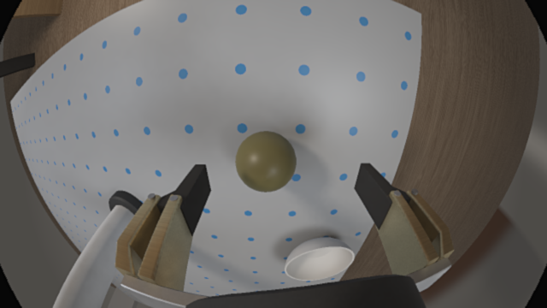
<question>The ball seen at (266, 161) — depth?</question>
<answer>14.2 centimeters</answer>
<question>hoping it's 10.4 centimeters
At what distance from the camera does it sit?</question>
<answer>14.2 centimeters</answer>
